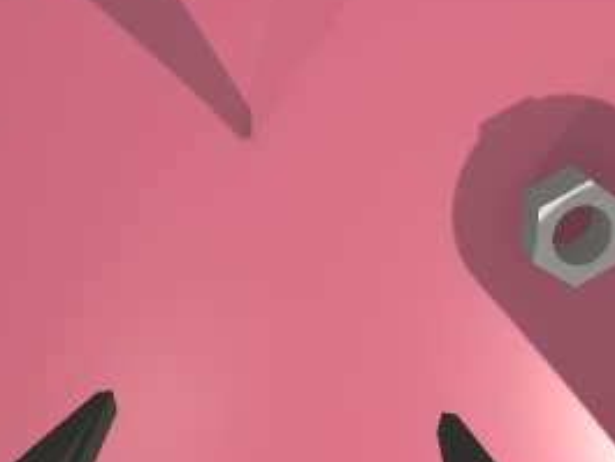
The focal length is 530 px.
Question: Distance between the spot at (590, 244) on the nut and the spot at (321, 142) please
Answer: about 3.8 inches

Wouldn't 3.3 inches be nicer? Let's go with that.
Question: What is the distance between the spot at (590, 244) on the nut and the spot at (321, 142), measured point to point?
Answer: about 3.8 inches

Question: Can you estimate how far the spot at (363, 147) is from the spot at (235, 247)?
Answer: about 2.2 inches

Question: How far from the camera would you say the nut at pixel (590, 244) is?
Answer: about 6.3 inches

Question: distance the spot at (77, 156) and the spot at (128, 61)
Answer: about 1.6 inches

